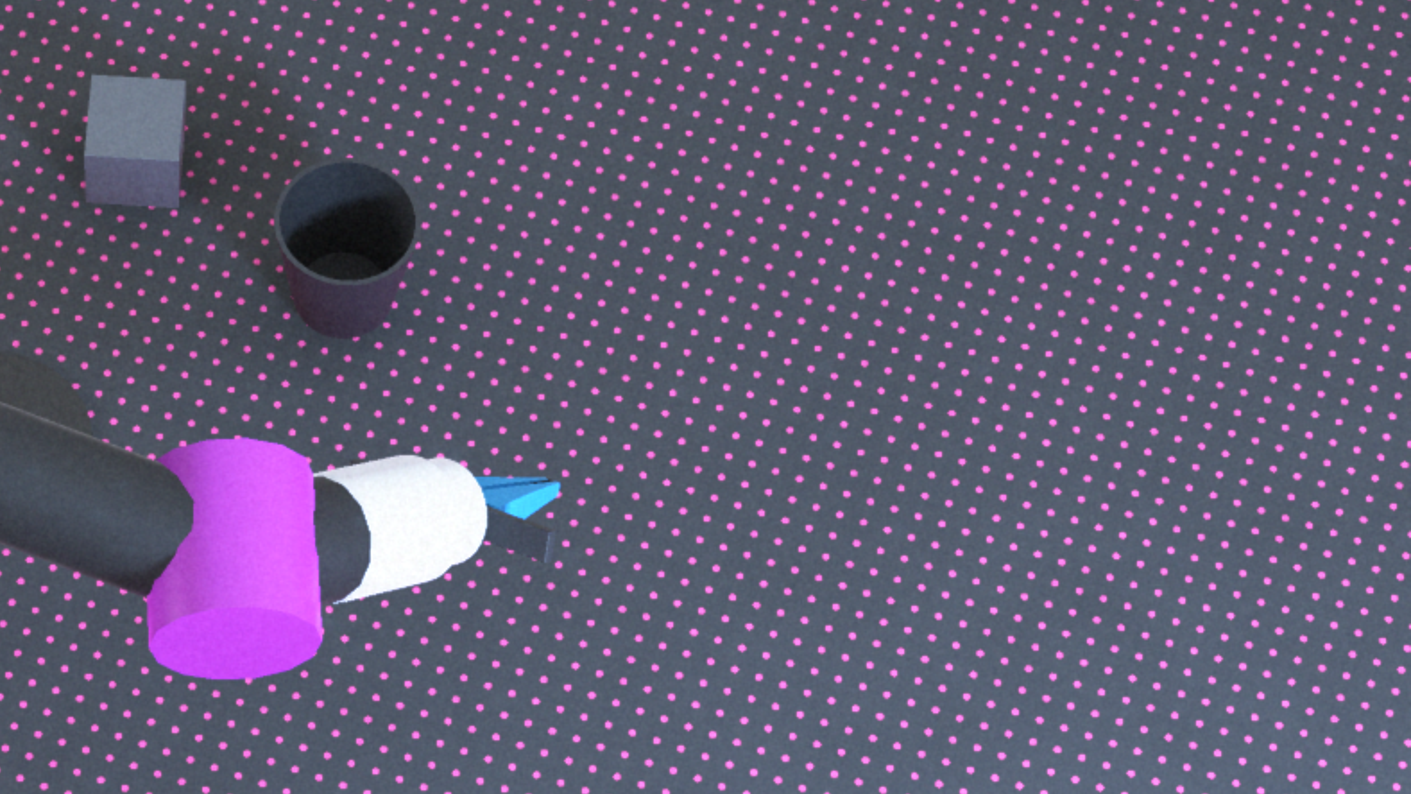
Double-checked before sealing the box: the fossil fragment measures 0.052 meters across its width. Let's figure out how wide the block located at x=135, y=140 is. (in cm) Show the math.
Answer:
Depth ≈ 278.6 cm
Opposite edges: (87, 138), (183, 144)
Size in pixels = sqrt((183 - 87)^2 + (144 - 138)^2) = 96 px
Focal length ≈ 4930 px
Actual size = depth * size in pixels / focal length = 278.6 * 96 / 4930 = 5.4 cm
